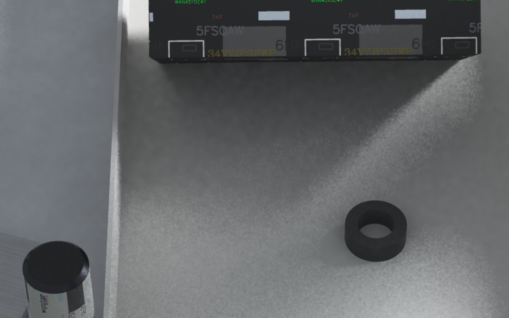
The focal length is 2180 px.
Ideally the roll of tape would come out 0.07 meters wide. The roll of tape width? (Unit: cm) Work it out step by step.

Distance from the camera ≈ 188.2 cm
Endpoints: (345, 229), (406, 232)
Span in the image = √((406 − 345)² + (232 − 229)²) = 61 px
Real span = distance from the camera × span in the image / focal length = 188.2 × 61 / 2180 = 5.3 cm
